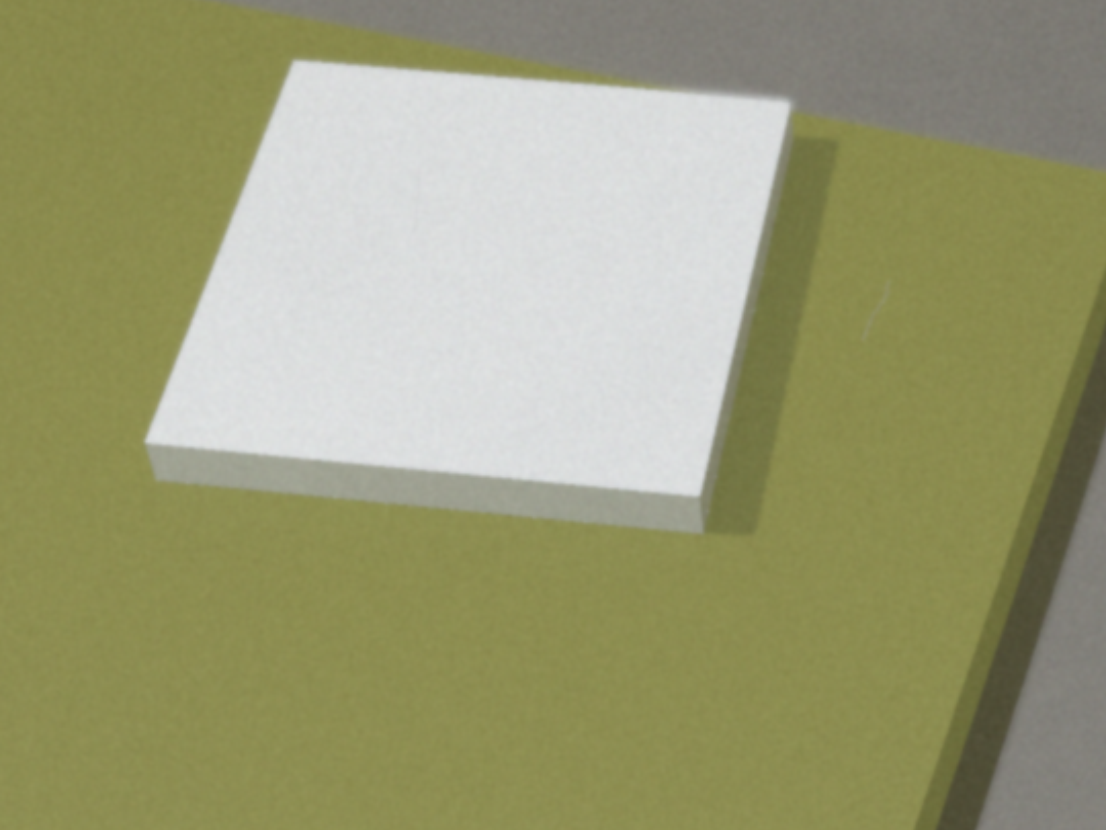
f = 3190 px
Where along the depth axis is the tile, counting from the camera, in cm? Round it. Somewhere near 41 cm.
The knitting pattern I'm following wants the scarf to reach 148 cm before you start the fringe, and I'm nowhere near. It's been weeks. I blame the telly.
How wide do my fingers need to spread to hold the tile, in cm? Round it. 7 cm wide.
